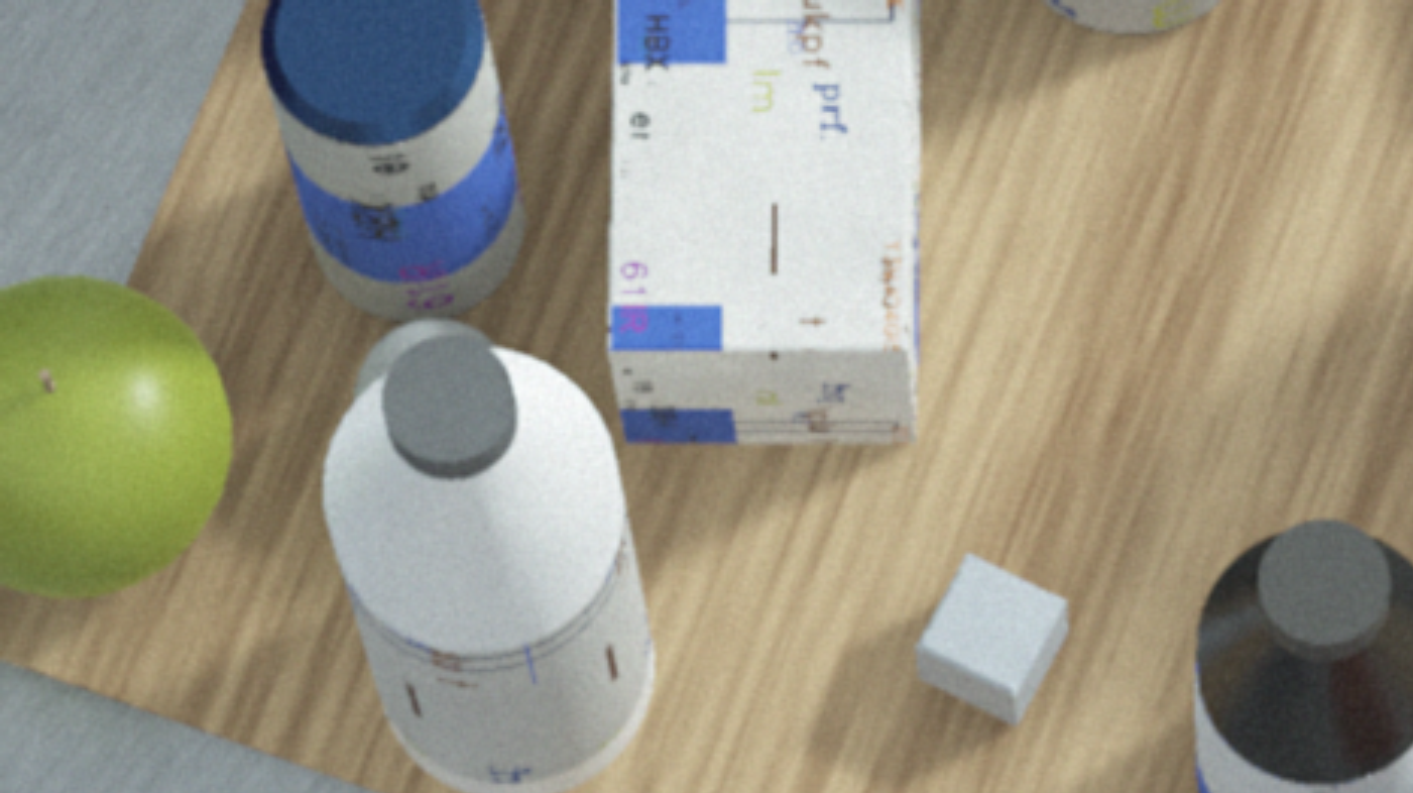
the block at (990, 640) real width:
0.1 feet
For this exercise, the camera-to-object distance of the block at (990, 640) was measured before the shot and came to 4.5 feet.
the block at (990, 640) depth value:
4.5 feet
